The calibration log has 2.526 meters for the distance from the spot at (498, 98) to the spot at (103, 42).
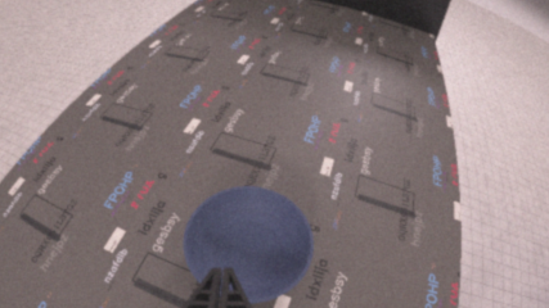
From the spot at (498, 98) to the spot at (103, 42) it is 2.526 meters.
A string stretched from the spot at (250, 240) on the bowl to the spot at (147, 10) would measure 2.261 meters.
